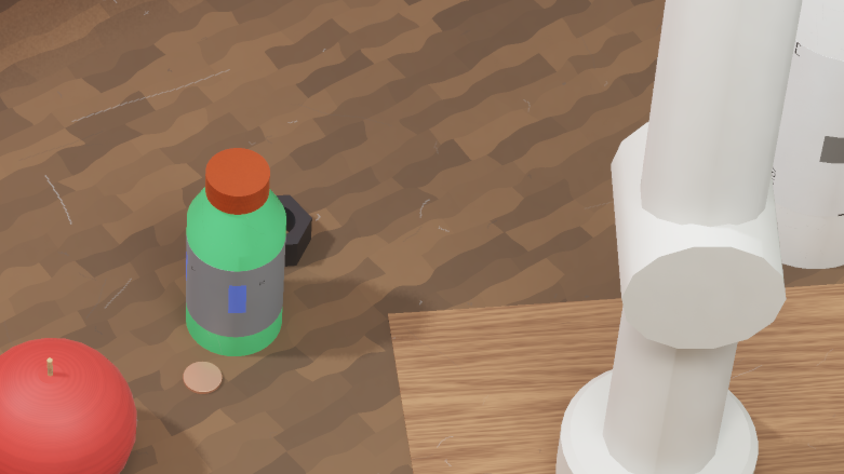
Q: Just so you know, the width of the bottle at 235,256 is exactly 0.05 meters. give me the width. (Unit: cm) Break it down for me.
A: Physical size ≈ 5.0 cm (as stated)
No estimate is needed, so the answer is 5.0 cm.
